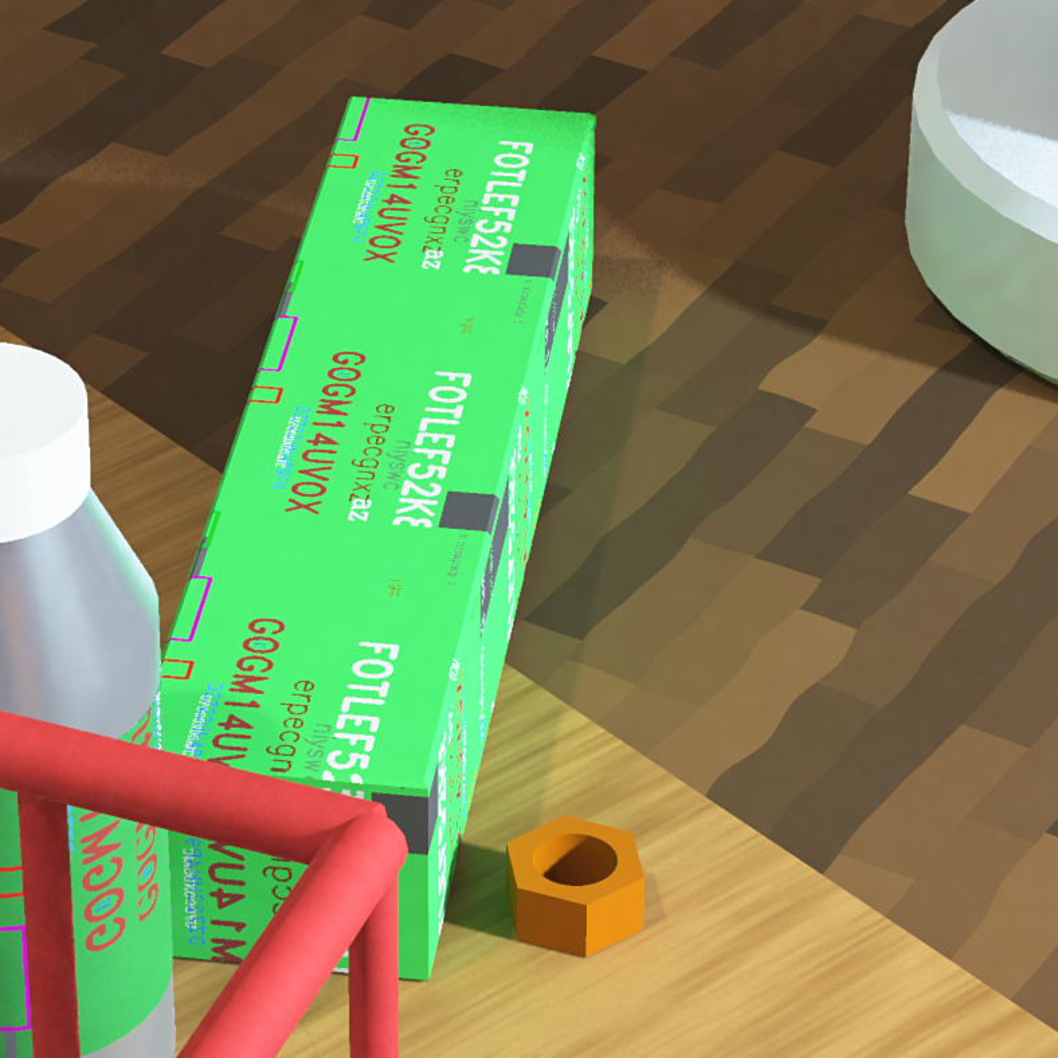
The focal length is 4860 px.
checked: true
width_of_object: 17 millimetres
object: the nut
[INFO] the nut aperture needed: 17 millimetres.
